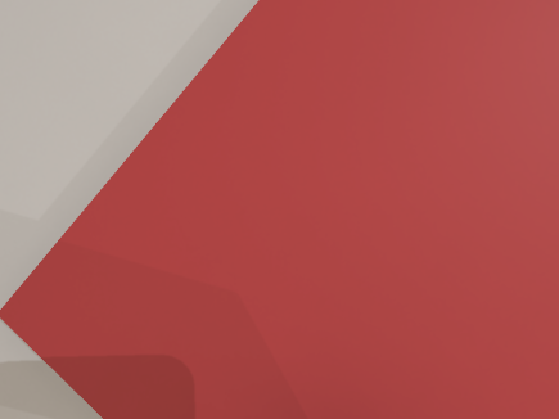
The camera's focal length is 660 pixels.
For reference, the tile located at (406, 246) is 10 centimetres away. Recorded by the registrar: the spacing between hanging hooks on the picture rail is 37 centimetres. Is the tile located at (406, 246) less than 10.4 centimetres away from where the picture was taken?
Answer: yes
